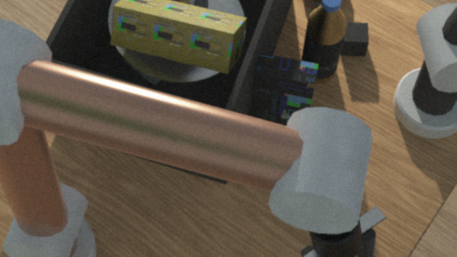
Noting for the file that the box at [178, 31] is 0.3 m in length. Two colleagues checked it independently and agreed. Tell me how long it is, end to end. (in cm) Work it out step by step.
Actual size = 30.0 cm (your figure)
No estimate is needed, so the answer is 30.0 cm.
